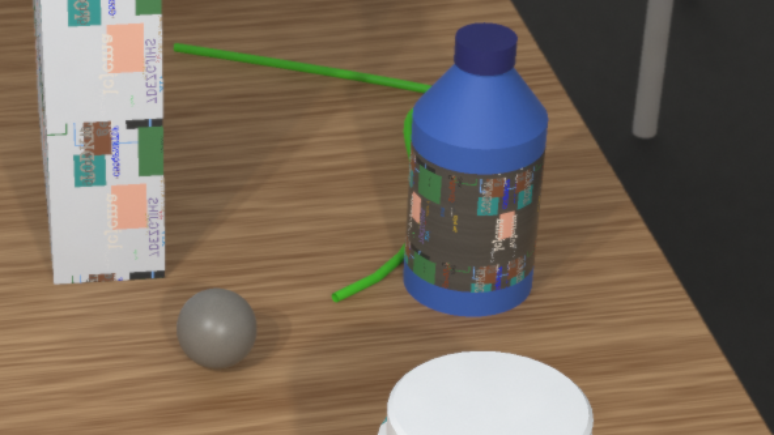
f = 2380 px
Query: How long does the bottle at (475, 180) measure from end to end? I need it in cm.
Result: 14.9 cm
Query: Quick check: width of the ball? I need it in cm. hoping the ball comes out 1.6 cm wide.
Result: 3.9 cm
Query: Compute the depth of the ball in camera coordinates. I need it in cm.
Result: 115.1 cm
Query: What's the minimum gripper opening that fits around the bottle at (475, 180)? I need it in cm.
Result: 6.5 cm
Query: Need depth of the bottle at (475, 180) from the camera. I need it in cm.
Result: 116.3 cm
